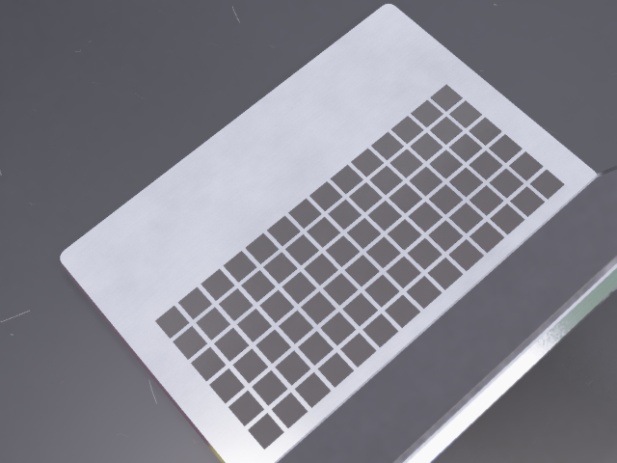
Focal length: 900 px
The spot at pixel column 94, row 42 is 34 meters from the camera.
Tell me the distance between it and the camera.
I think there's been a mix-up: it looks like 0.697 meters, not 34 meters.
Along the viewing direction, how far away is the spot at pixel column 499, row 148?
about 0.616 meters
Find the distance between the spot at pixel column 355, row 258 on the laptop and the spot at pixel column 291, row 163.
about 0.084 meters
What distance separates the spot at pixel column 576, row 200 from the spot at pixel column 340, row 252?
about 0.155 meters
